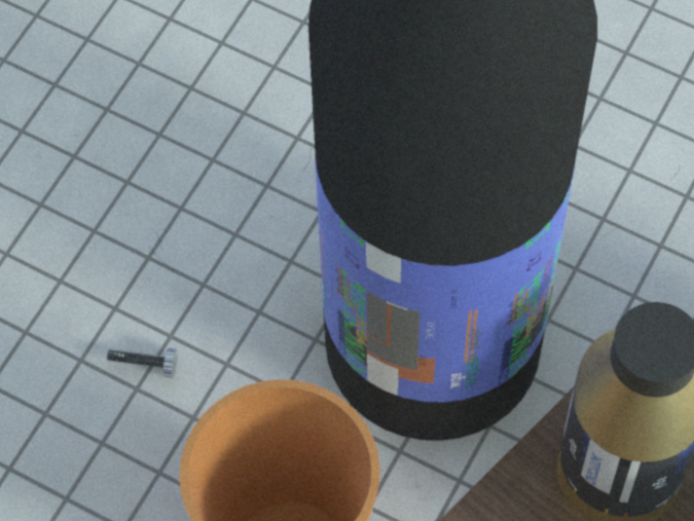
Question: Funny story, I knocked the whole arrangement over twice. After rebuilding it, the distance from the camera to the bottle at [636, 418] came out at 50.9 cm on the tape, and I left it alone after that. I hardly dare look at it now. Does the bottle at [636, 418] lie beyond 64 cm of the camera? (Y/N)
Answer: N

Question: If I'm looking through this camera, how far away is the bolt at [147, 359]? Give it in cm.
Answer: The depth is 59 cm.

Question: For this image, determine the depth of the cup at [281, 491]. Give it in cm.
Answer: The camera is 56.7 cm from the cup at [281, 491].

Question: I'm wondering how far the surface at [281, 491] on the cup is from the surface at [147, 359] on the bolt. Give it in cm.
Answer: I get 5.9 cm.

